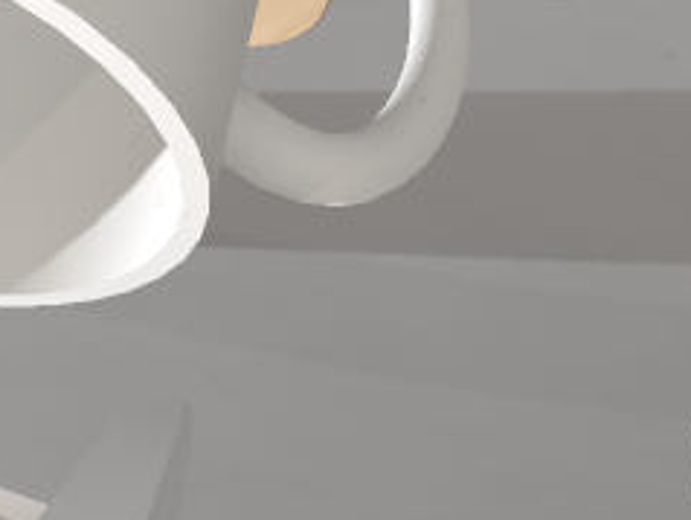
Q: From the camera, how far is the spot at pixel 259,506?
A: 608 mm
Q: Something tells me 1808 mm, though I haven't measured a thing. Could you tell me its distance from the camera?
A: 608 mm
